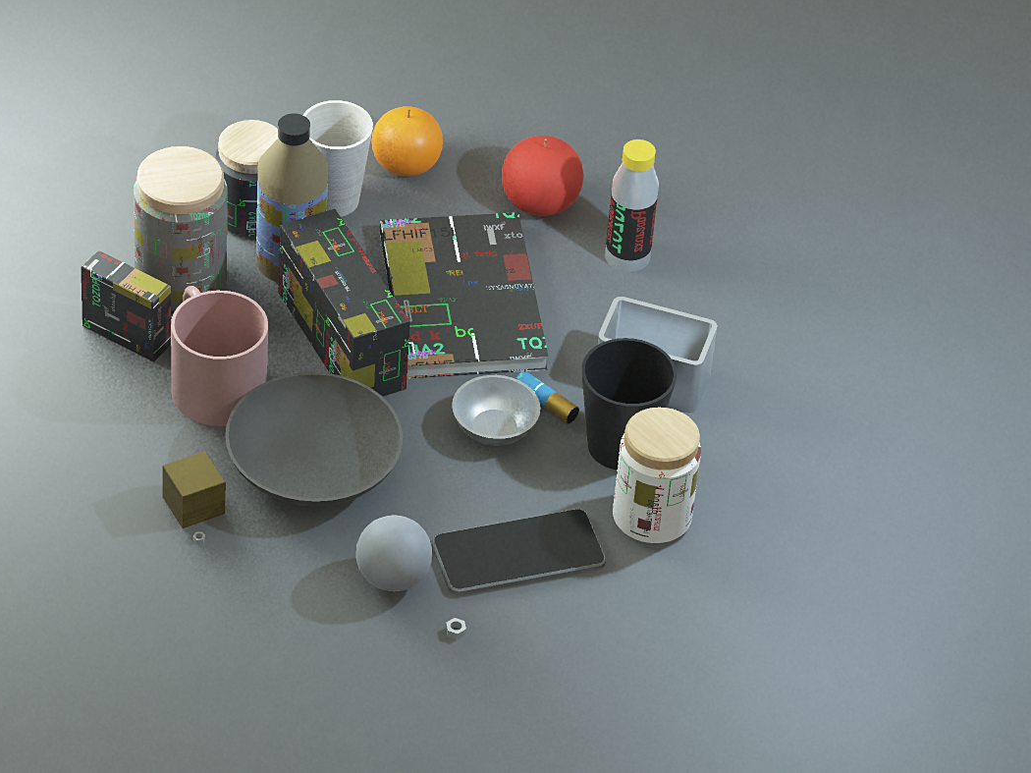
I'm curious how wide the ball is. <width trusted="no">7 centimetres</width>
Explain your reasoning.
Distance from the camera ≈ 341.4 cm
Edge pixels: (356, 553), (431, 553)
Apparent size = 431 - 356 = 75 px
Focal length ≈ 3930 px
Physical size = distance from the camera × apparent size / focal length = 341.4 × 75 / 3930 = 6.5 cm
